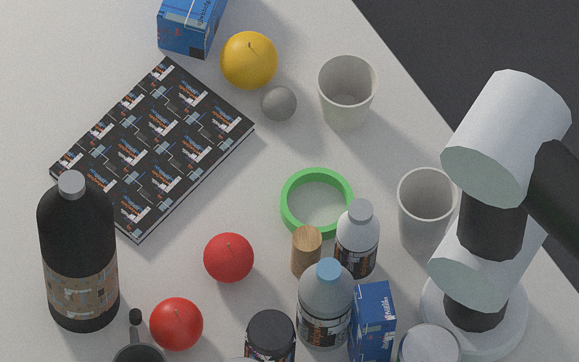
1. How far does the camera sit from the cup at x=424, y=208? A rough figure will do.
about 3 meters
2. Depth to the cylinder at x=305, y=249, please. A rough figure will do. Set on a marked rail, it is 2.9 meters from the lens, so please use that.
2.9 meters
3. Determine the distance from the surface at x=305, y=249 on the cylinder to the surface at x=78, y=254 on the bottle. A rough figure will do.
about 0.3 meters
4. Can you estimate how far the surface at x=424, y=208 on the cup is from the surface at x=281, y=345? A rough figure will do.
about 0.3 meters
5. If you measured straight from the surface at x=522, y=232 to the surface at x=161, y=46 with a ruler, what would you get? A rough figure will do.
about 0.6 meters
